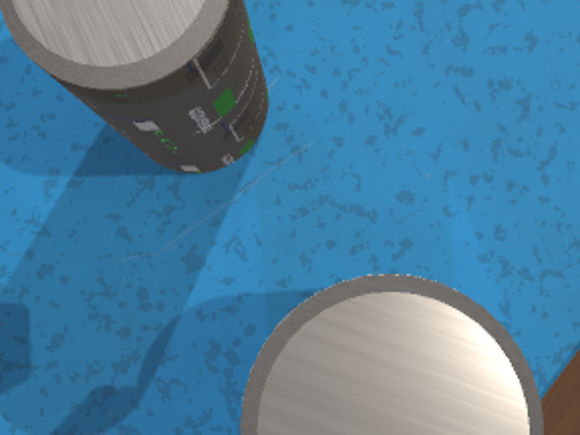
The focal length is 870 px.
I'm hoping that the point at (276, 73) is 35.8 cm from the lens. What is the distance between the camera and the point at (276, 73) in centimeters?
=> 32.3 centimetres
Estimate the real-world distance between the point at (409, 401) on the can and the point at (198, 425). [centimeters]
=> 13.9 centimetres
